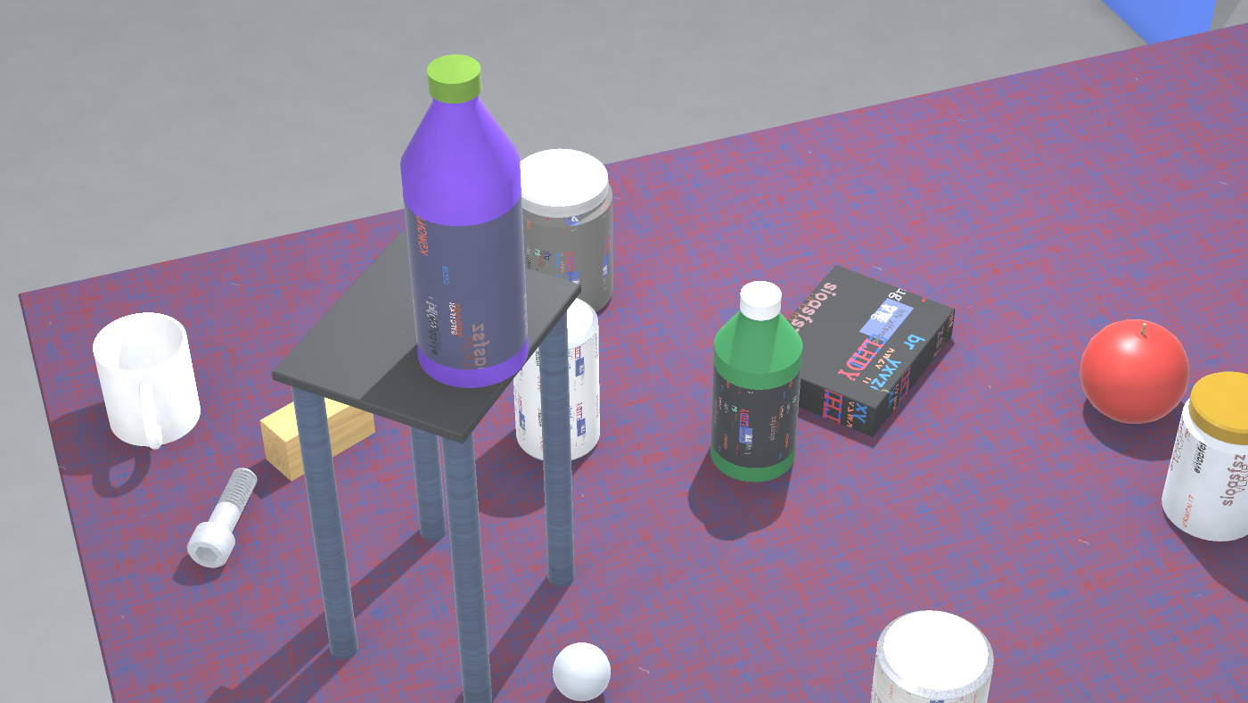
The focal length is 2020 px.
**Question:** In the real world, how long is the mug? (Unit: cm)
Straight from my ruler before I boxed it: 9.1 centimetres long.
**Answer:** 9.1 centimetres

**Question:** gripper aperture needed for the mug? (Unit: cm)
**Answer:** 5.8 centimetres

